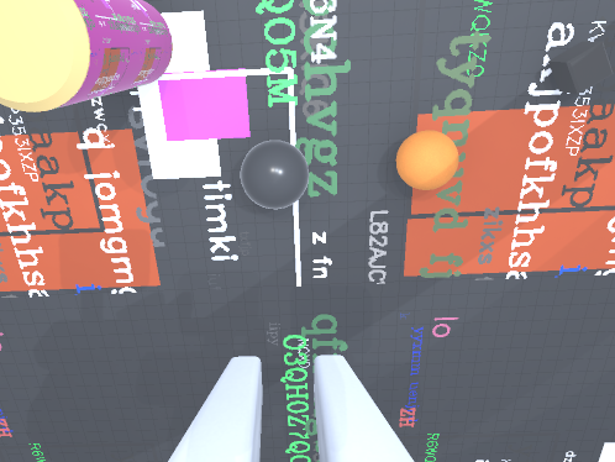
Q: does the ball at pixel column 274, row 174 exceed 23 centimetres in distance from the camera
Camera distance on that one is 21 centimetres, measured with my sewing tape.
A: no
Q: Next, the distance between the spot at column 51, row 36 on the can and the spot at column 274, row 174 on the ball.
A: 11.3 centimetres
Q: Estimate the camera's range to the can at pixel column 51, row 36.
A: 11.7 centimetres
